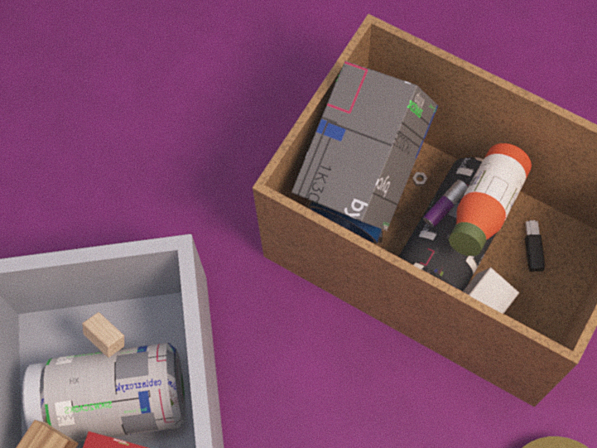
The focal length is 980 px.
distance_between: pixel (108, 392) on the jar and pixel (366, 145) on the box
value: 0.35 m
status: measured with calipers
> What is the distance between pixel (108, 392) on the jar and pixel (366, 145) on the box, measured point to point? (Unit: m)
0.35
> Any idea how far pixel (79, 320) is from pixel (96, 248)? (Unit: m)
0.143
